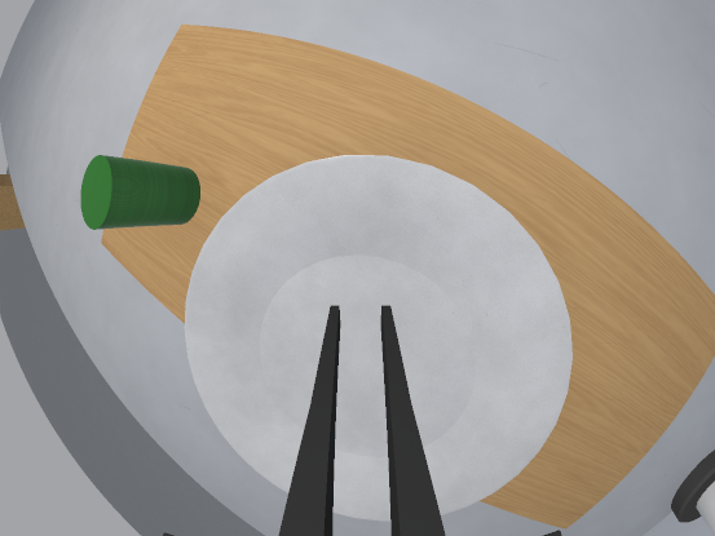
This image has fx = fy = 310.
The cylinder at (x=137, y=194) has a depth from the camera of 141 mm.
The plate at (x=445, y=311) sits 158 mm from the camera.
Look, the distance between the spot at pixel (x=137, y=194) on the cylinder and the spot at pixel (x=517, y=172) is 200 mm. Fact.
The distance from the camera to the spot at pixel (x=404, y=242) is 151 mm.
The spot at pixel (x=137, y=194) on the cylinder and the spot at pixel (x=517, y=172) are 200 mm apart.
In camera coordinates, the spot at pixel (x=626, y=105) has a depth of 114 mm.
